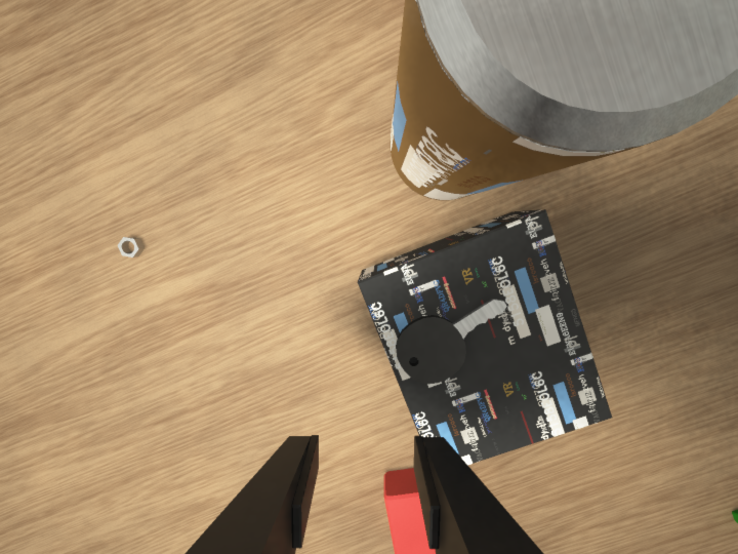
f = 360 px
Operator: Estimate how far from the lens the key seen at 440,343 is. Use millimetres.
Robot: 147
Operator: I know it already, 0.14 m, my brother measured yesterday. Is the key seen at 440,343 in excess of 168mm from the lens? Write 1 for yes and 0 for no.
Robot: 0
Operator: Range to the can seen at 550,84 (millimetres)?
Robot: 44
